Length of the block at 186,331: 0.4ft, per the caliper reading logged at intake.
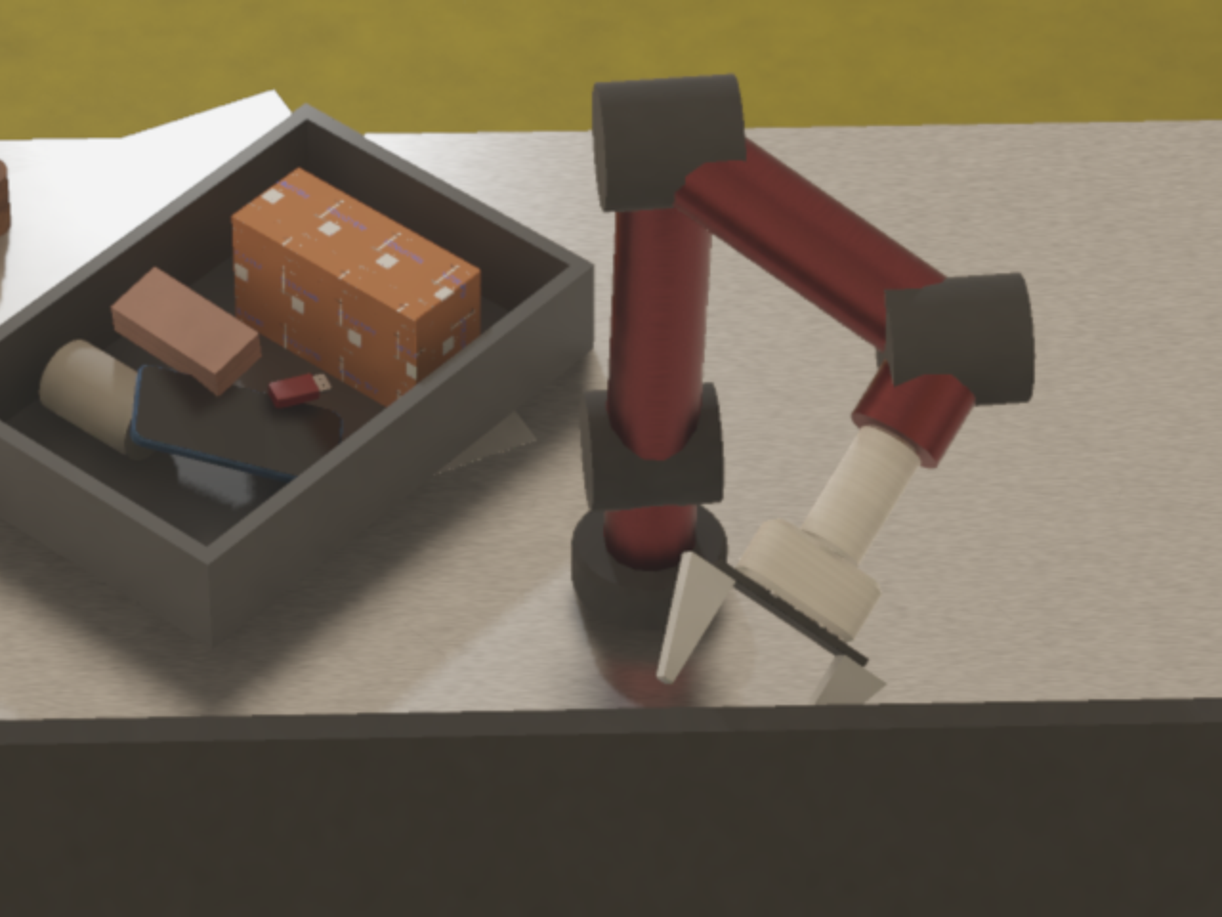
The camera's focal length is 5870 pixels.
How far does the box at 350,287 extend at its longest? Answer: 0.7ft
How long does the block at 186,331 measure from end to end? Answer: 0.4ft
